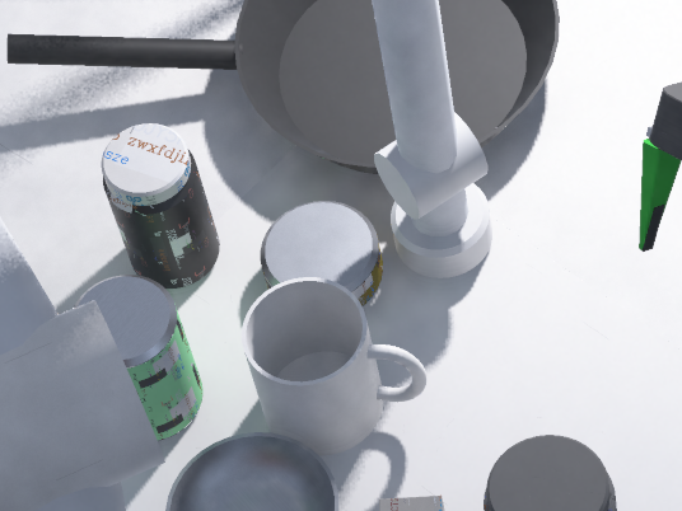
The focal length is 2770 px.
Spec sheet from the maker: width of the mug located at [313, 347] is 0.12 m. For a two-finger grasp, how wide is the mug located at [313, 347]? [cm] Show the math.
Real size ≈ 12.0 cm (your figure)
Answer: 12.0 cm
